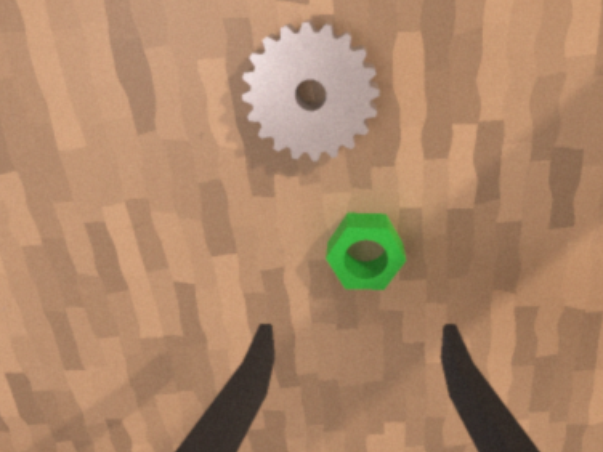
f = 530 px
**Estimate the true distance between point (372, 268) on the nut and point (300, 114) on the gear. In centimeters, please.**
6.6

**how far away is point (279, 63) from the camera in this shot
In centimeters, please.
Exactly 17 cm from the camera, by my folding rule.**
17

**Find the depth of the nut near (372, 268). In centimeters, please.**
20.4

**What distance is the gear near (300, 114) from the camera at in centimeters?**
17.6

